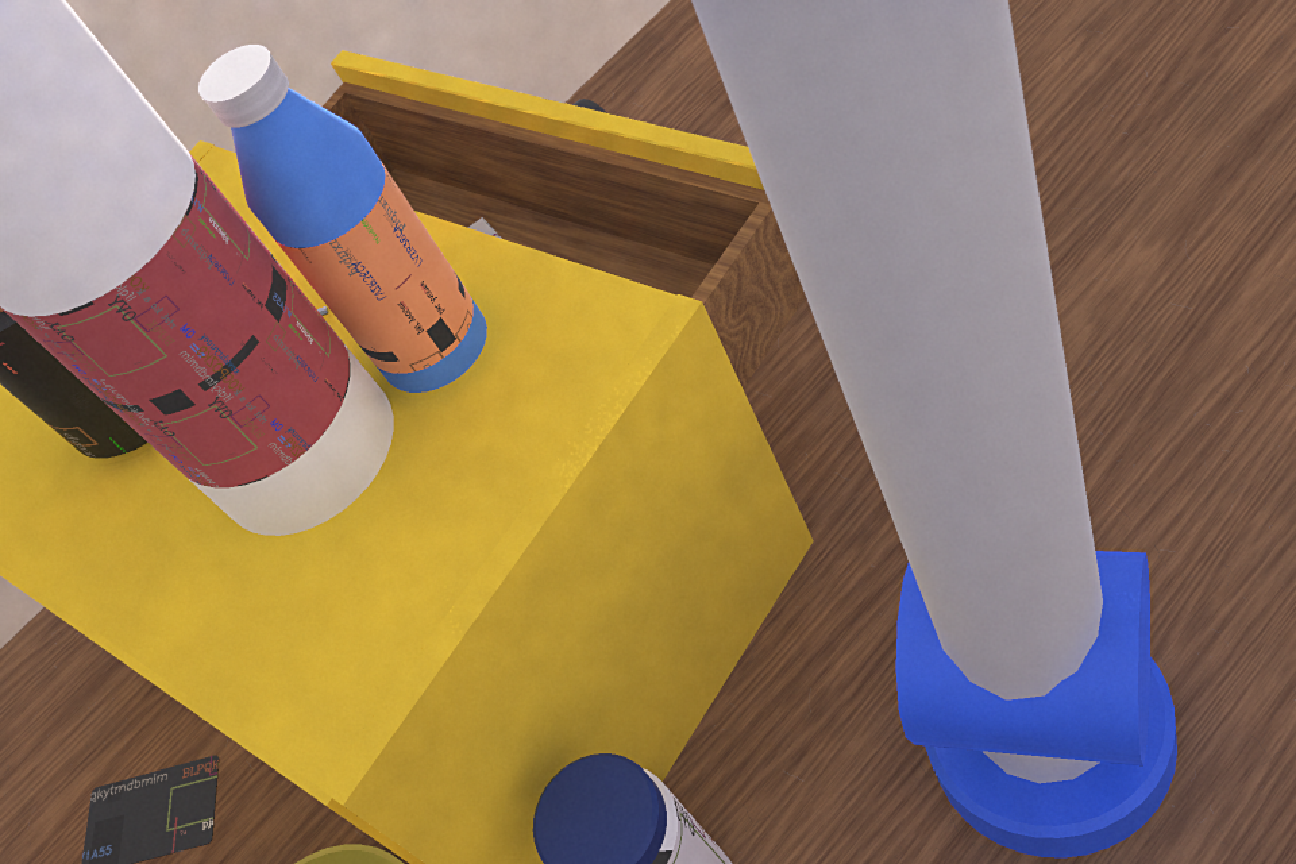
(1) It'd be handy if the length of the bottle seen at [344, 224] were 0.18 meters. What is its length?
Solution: ~0.171 meters.
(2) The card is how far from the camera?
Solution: ~0.798 meters.
